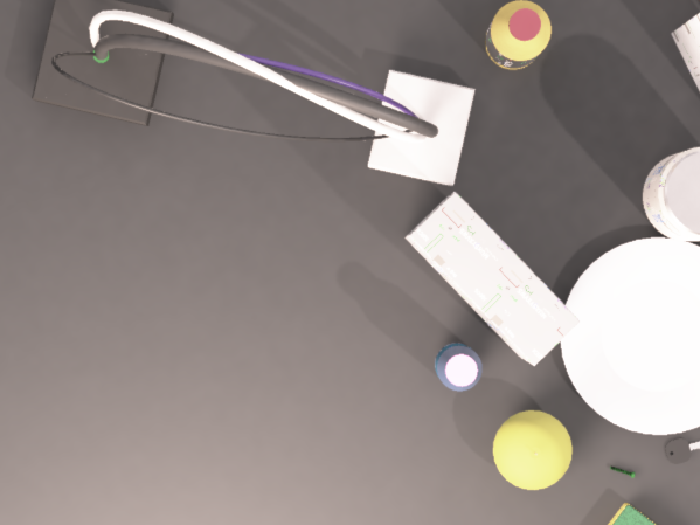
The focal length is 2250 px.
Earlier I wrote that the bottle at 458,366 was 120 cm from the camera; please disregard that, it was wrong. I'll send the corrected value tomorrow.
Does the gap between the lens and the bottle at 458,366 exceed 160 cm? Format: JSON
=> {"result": true}
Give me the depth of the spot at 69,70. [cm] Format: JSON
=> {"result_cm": 226}
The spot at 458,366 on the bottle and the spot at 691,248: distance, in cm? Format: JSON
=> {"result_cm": 29}
